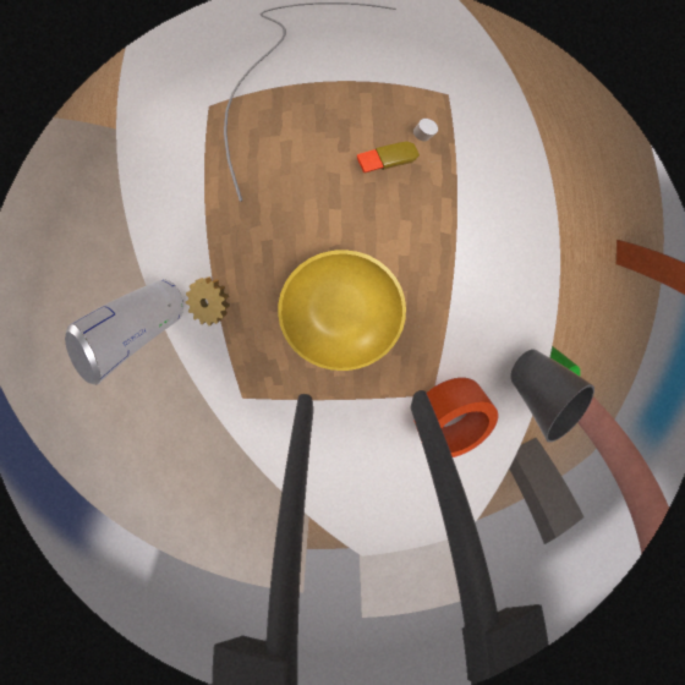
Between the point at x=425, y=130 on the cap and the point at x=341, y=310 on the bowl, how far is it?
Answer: 18.6 centimeters
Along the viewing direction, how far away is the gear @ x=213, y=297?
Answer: 19.7 centimeters
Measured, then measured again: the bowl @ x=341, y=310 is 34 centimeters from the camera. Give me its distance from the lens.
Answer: 34 centimeters
